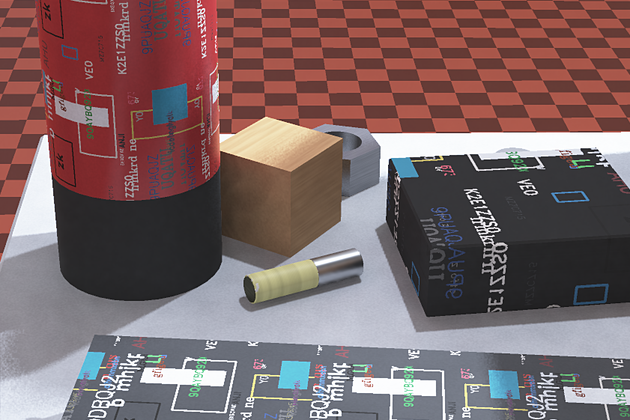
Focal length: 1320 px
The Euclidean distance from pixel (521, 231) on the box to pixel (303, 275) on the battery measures 3.1 inches.
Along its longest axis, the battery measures 1.8 inches.
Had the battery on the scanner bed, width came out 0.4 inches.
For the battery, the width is 0.4 inches.
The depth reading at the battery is 18.5 inches.
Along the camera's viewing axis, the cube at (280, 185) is 19.1 inches out.
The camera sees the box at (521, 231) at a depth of 18.2 inches.
